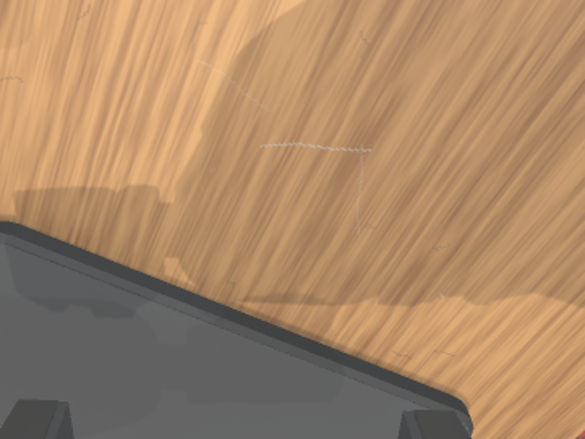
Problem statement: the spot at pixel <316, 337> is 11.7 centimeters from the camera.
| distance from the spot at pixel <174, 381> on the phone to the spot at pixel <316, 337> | 3.1 centimeters. |
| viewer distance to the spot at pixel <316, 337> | 11.7 centimeters. |
